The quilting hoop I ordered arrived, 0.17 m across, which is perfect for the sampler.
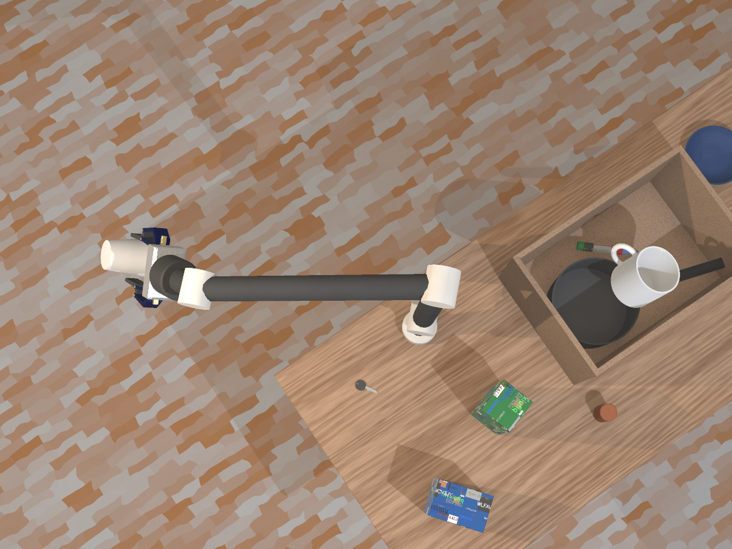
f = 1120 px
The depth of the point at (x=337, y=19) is 3.28 m.
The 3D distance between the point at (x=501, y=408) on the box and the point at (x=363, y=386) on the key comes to 0.32 m.
